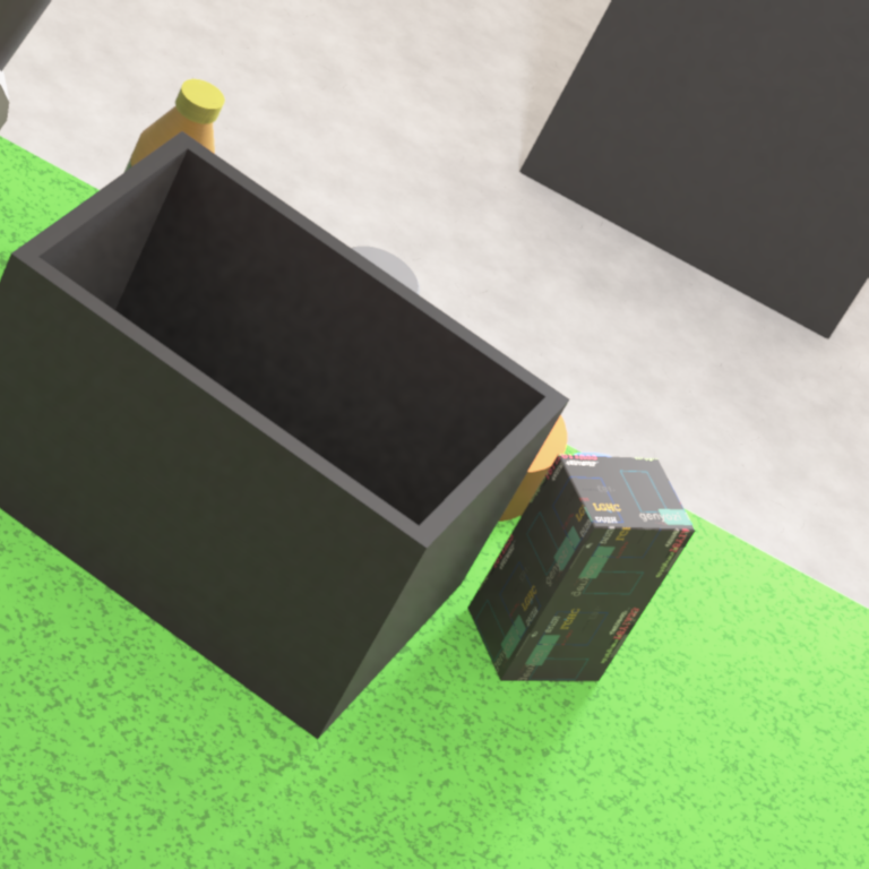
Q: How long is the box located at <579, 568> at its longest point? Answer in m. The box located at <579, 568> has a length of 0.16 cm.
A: I think there's been a mix-up: it looks like 0.16 meters, not 0.16 cm.
